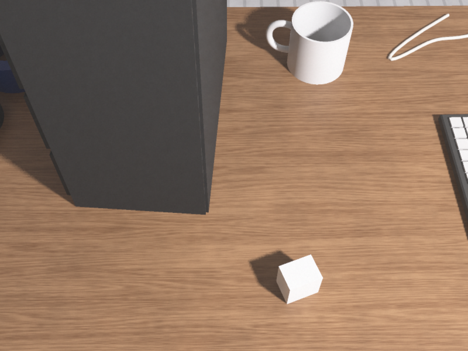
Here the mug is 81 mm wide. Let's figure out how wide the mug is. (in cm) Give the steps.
Physical size = 8.1 cm (from the question)
No estimate is needed, so the answer is 8.1 cm.
